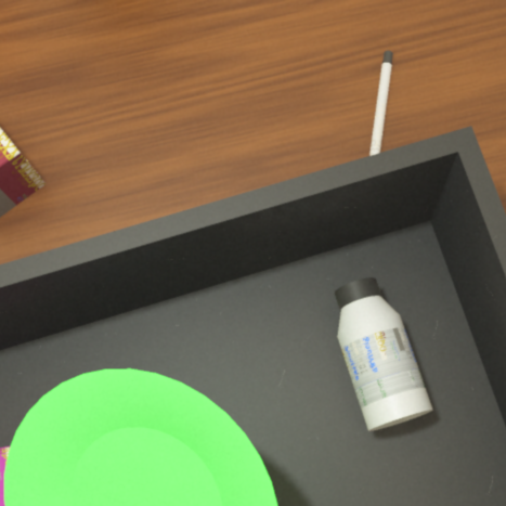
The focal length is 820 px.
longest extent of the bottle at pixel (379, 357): 10 centimeters
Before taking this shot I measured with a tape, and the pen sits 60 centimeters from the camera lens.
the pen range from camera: 60 centimeters
